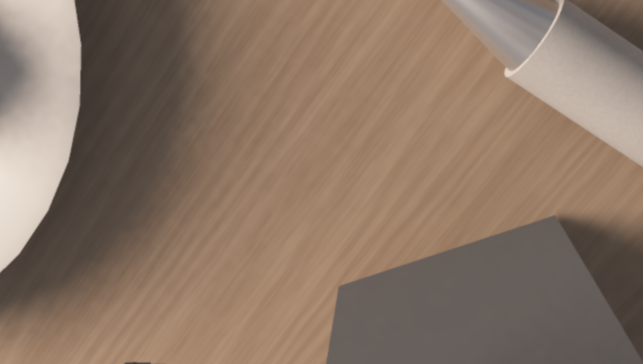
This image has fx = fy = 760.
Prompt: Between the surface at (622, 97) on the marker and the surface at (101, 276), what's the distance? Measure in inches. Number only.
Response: 4.8

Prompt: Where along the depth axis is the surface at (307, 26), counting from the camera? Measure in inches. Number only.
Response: 6.4

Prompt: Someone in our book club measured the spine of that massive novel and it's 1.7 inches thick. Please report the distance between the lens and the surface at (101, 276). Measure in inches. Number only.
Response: 7.3

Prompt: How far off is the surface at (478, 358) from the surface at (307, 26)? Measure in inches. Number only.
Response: 3

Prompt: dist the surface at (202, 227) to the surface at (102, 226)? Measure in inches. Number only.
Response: 0.9

